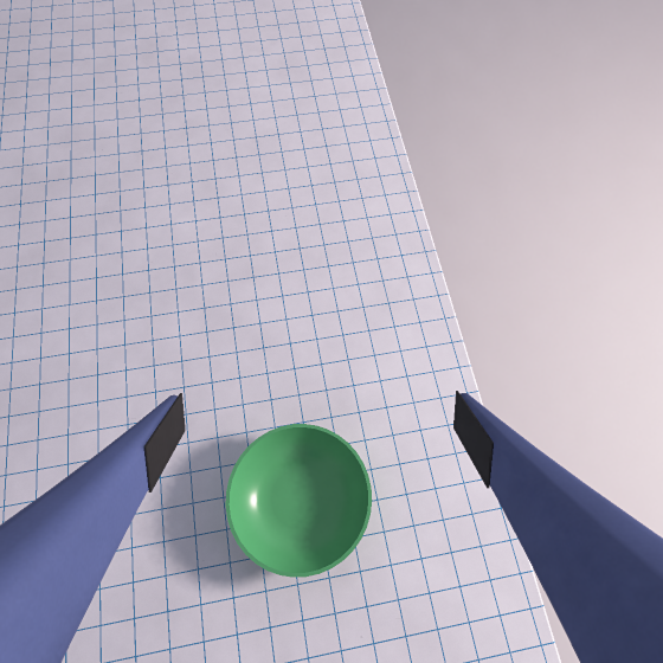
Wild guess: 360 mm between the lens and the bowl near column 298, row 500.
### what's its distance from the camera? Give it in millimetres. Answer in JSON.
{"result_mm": 439}

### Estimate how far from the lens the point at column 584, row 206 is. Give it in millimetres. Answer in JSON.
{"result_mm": 1601}

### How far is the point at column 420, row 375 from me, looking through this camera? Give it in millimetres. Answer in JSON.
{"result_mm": 490}

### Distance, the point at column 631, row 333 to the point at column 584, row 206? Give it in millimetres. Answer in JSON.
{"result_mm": 438}

